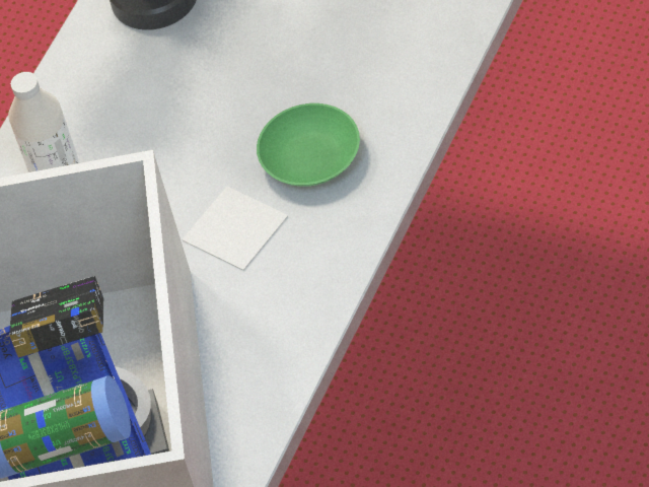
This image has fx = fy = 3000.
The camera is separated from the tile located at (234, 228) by 11.2 ft.
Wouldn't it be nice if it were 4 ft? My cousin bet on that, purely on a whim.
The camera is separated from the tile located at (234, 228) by 11.2 ft.
